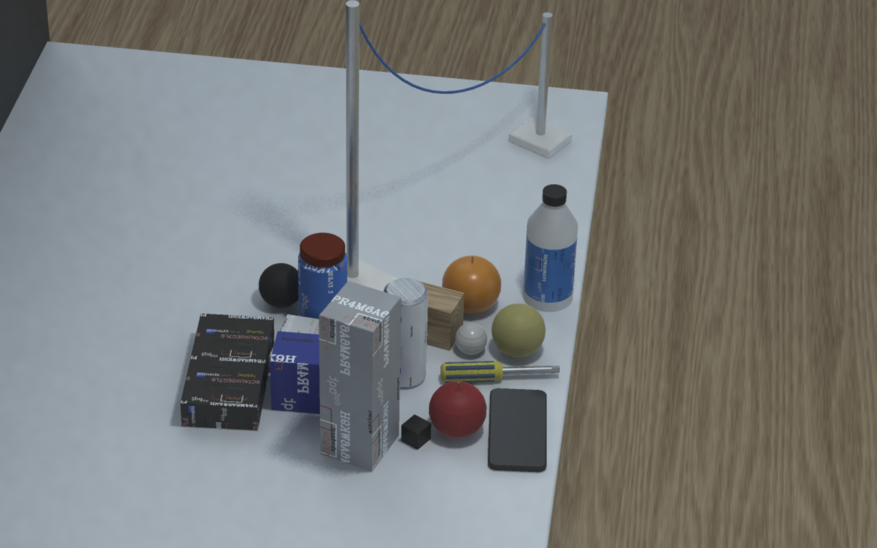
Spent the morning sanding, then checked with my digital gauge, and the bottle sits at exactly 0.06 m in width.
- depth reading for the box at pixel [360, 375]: 2.46 m.
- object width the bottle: 0.06 m.
